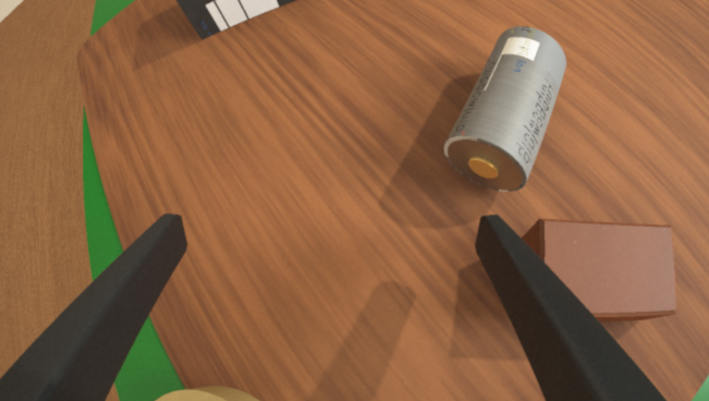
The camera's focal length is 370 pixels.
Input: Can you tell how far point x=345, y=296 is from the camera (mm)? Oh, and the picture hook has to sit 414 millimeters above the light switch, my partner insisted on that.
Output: That's 136 millimeters.
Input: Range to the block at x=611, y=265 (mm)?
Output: It's 98 millimeters away.
